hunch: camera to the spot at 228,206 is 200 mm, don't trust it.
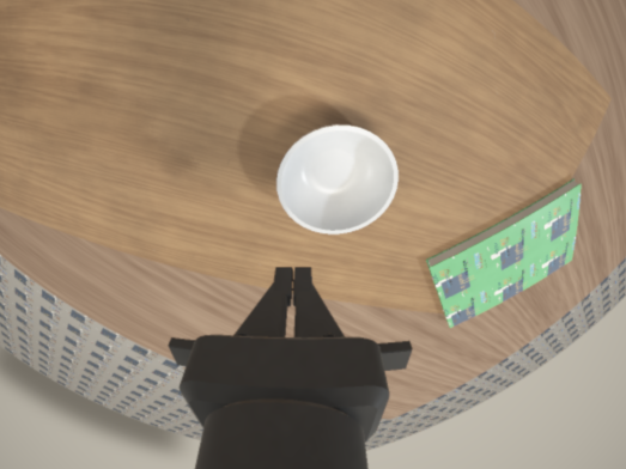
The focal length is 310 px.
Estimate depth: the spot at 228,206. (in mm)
246 mm
